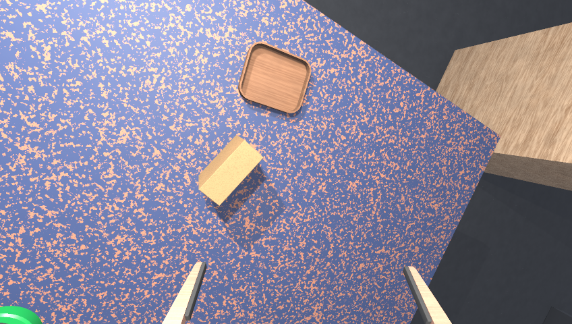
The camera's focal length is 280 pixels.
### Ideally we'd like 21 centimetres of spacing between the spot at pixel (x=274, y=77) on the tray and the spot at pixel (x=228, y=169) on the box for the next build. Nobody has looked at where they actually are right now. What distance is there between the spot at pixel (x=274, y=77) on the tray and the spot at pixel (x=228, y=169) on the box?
19 centimetres.

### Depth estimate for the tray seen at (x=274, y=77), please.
48 centimetres.

